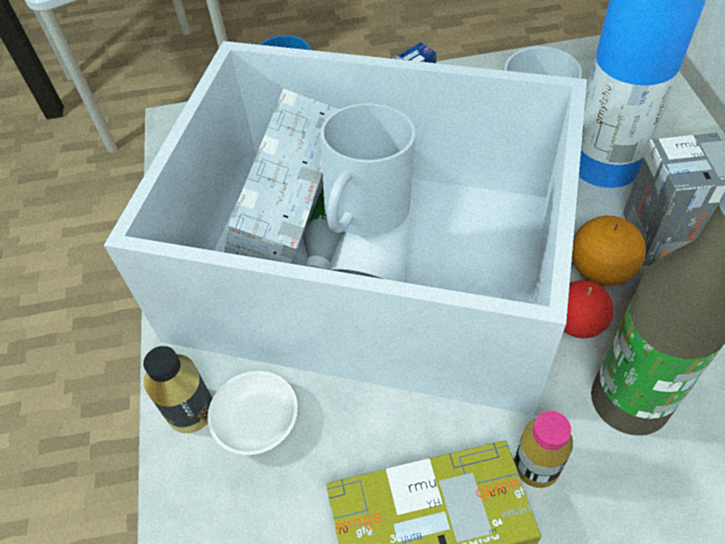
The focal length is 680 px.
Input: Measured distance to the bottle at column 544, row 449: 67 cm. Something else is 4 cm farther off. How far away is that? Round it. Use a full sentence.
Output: It works out to 71 cm.
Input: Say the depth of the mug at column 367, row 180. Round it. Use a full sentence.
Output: Relative to the camera, the mug at column 367, row 180 sits at a depth of 72 cm.
